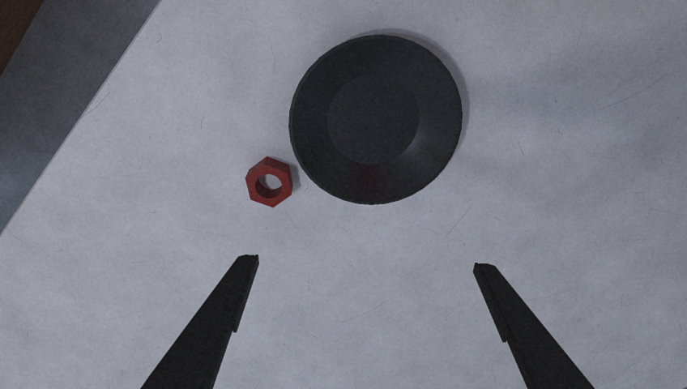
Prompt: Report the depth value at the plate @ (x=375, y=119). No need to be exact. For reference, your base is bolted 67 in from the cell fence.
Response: about 14 in

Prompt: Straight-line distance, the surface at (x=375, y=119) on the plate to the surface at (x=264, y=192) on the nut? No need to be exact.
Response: about 5 in

